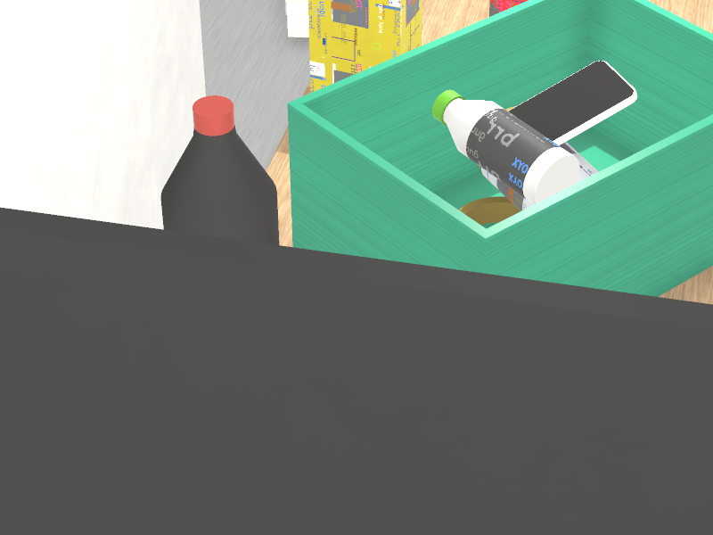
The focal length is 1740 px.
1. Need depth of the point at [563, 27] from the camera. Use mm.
1720 mm
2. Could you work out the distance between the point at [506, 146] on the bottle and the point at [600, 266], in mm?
131 mm
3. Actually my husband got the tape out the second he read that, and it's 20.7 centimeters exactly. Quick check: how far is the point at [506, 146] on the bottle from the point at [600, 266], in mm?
207 mm
